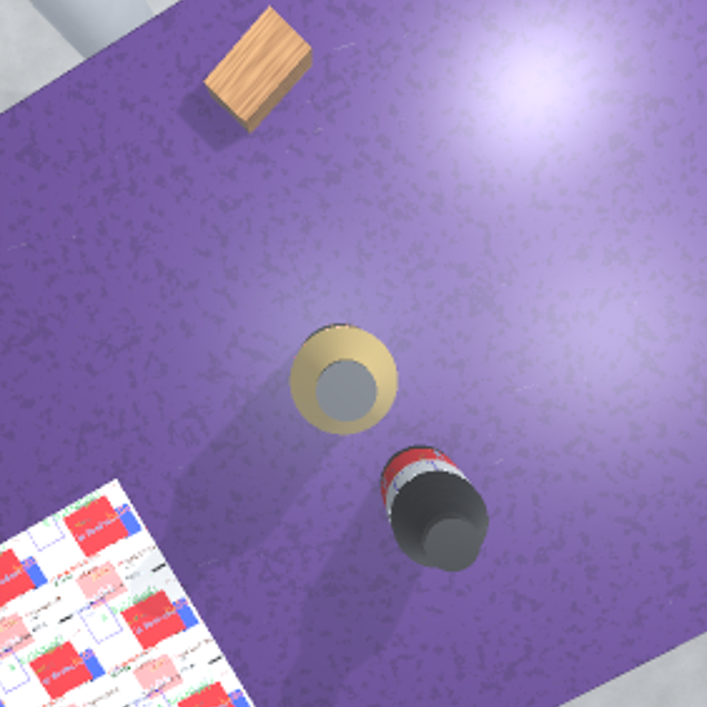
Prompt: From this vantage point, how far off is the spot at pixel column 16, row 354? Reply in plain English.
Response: It's about 599 millimeters away.

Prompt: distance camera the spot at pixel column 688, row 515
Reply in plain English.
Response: Approximately 623 millimeters.

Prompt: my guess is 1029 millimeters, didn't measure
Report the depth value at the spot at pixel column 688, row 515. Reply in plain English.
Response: Its depth is about 623 millimeters.

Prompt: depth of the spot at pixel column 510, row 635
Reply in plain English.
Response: Depth: 623 millimeters.

